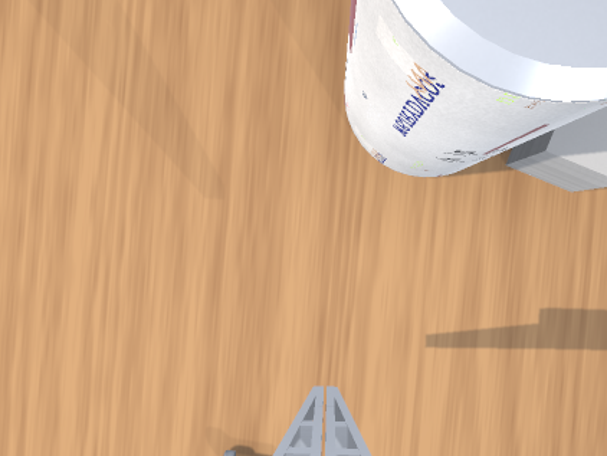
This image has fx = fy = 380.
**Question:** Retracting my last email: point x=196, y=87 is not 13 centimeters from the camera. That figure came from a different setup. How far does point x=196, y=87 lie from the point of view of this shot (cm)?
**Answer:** 17.6

